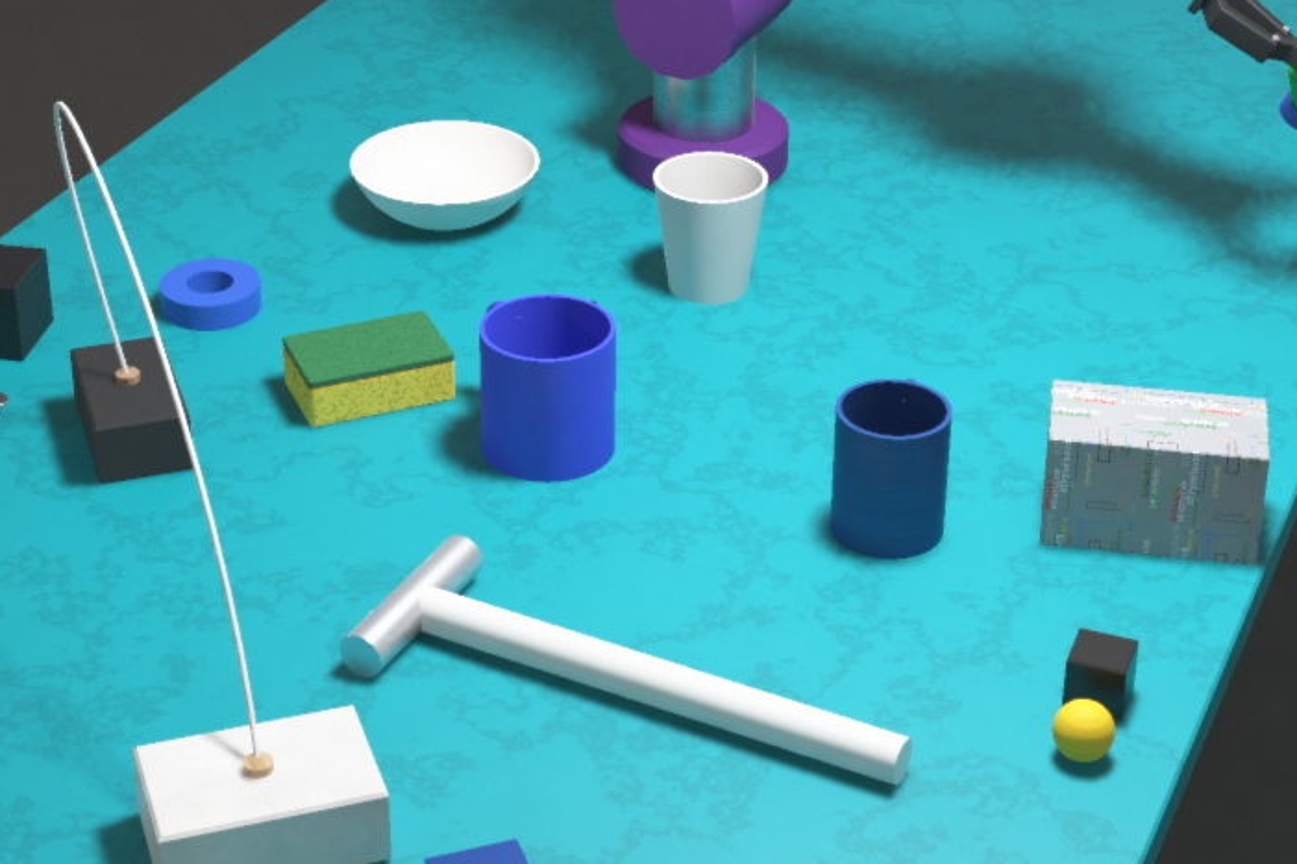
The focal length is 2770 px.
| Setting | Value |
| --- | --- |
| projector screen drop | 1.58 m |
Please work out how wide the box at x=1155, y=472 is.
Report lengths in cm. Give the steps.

Distance from the camera ~ 159.1 cm
Endpoints: (1045, 462), (1266, 482)
Apparent size = sqrt((1266 - 1045)**2 + (482 - 462)**2) = 222 px
True size = distance from the camera * apparent size / focal length = 159.1 * 222 / 2770 = 12.8 cm
